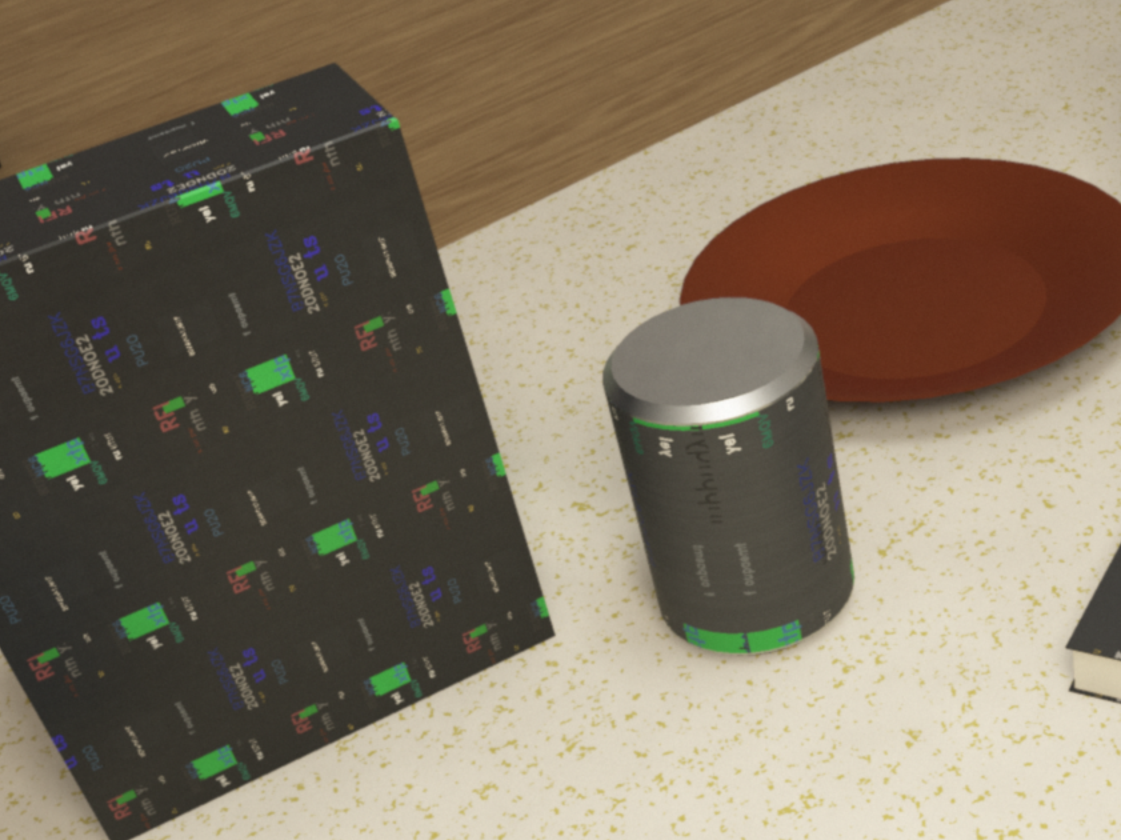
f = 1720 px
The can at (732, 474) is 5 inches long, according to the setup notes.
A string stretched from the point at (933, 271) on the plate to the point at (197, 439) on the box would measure 15 inches.
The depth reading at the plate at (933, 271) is 32 inches.
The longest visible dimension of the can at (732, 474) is 5 inches.
